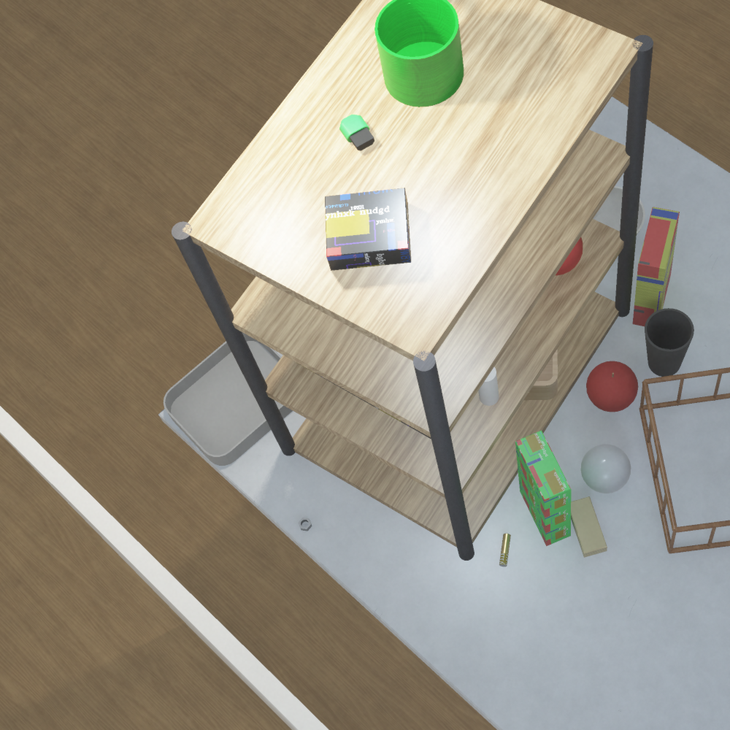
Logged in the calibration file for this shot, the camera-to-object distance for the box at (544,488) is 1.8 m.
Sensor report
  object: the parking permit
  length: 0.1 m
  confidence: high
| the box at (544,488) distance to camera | 1.8 m |
